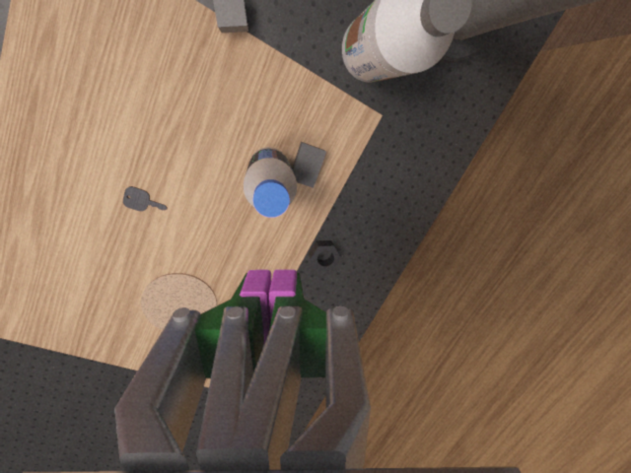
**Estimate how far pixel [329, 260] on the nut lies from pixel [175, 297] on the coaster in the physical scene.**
22.6 centimetres.

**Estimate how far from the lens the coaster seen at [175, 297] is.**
44 centimetres.

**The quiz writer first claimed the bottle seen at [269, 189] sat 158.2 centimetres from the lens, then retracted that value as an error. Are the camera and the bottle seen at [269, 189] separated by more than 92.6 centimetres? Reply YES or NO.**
NO.

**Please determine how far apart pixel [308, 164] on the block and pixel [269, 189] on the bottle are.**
13.9 centimetres.

